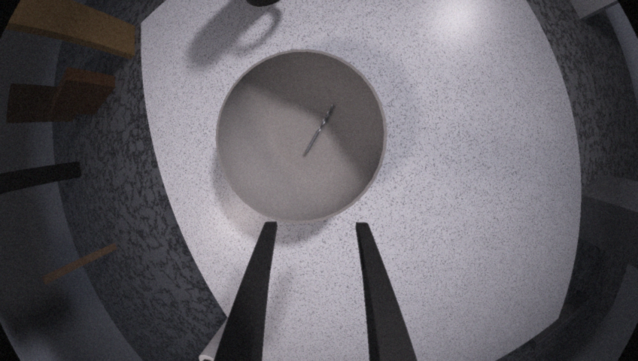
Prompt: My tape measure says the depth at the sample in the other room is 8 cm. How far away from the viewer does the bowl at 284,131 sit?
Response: approximately 24.8 cm

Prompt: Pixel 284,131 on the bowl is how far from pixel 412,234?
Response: approximately 20.1 cm

